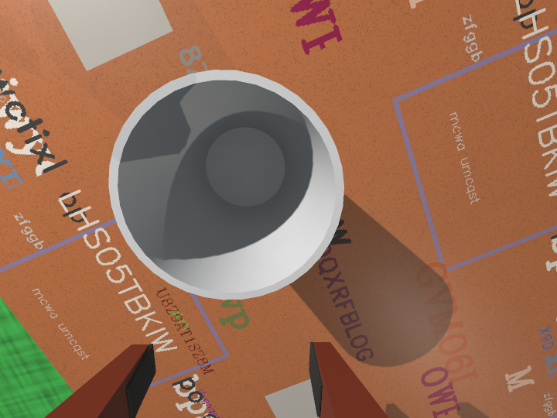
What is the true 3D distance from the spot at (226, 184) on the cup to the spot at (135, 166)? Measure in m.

0.084

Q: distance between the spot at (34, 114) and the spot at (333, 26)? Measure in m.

0.189

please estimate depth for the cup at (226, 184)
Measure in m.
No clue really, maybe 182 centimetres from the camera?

0.188

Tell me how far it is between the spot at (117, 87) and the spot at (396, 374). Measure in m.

0.294

